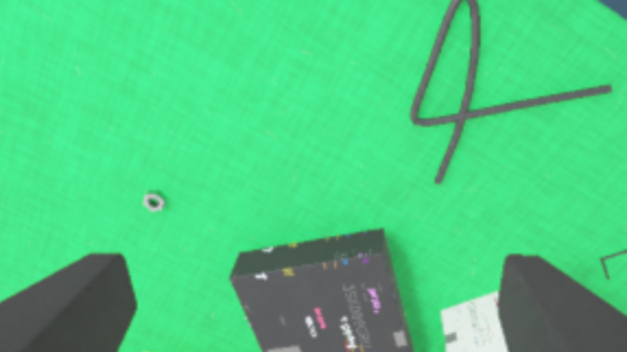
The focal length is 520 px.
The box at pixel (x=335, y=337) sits 474 millimetres from the camera.
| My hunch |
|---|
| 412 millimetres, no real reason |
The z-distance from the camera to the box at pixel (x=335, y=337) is 474 millimetres.
